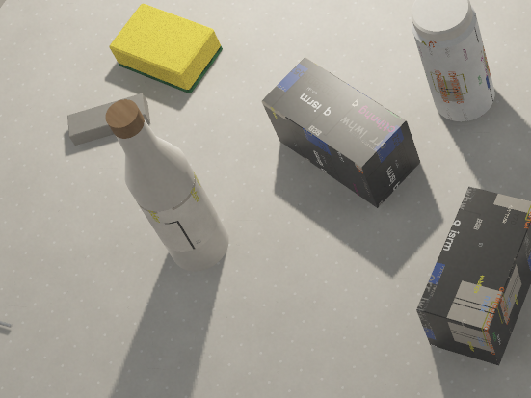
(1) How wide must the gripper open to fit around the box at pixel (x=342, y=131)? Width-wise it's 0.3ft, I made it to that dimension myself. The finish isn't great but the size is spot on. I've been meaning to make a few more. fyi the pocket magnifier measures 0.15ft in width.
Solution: 0.3ft
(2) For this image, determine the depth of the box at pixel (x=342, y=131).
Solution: 4.9ft
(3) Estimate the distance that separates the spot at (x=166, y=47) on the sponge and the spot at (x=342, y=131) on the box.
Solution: 0.9ft
